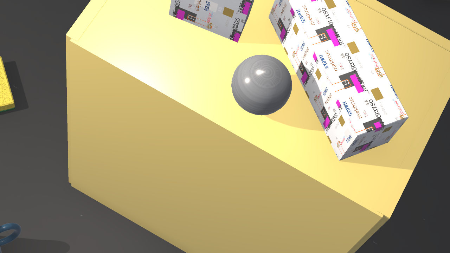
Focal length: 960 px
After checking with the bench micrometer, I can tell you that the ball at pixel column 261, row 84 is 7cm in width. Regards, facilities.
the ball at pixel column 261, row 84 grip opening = 7cm
